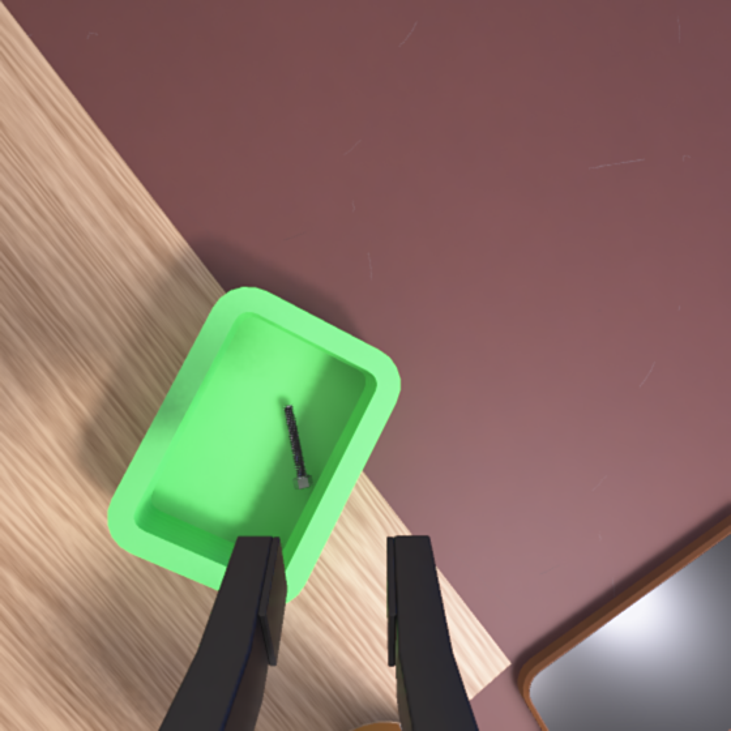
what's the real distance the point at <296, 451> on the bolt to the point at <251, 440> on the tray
18 mm
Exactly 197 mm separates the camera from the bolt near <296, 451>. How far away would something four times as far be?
788 mm
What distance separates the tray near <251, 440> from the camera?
199 mm
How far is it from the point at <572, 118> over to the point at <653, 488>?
159 mm
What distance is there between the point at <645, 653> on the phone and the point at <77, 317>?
257 mm
